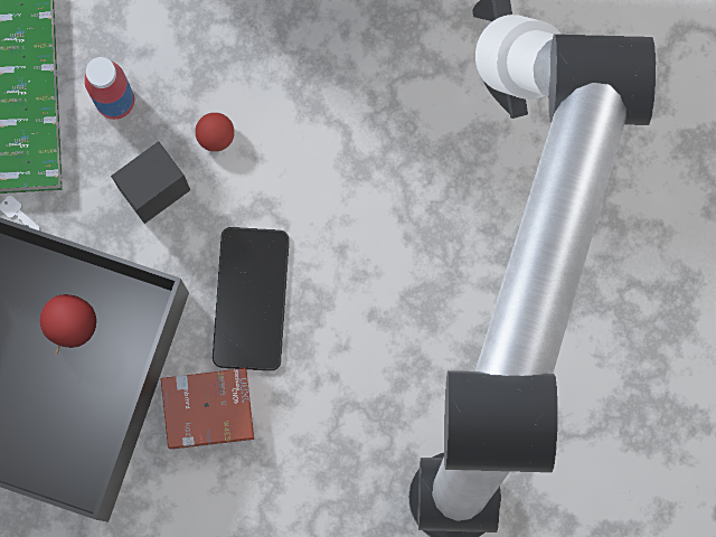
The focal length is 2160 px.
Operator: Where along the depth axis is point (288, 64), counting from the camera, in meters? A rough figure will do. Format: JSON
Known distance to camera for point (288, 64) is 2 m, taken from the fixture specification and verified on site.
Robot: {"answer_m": 2}
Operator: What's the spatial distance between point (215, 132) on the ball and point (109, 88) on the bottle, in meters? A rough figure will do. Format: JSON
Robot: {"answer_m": 0.1}
